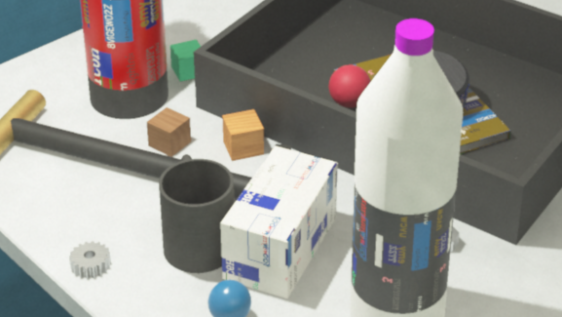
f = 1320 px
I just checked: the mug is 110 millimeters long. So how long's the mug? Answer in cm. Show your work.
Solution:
Physical span ≈ 11.0 cm (as stated)
There's nothing to calculate: the length is 11.0 cm.
